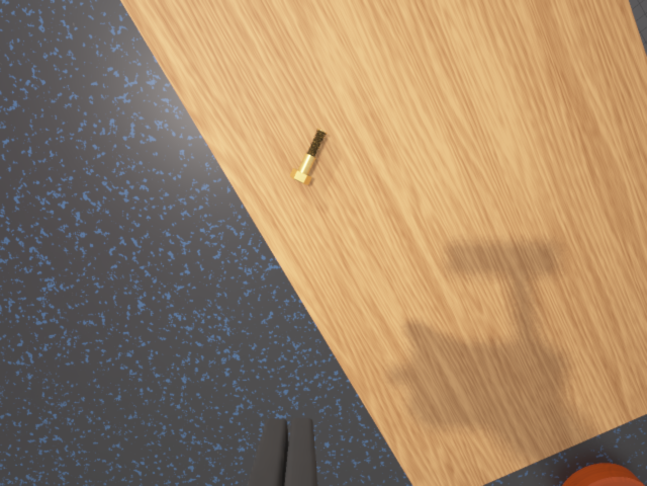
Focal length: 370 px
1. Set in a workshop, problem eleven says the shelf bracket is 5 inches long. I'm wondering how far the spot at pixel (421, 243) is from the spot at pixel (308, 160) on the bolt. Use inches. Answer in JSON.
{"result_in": 5}
